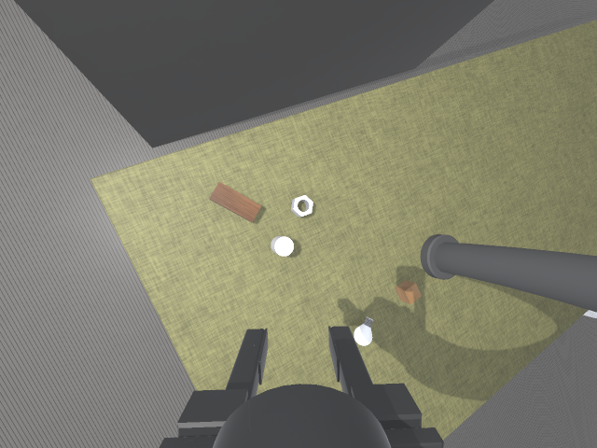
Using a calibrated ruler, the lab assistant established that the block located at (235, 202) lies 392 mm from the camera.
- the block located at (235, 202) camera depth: 392 mm
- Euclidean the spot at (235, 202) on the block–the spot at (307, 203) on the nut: 127 mm
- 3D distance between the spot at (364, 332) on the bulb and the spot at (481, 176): 466 mm
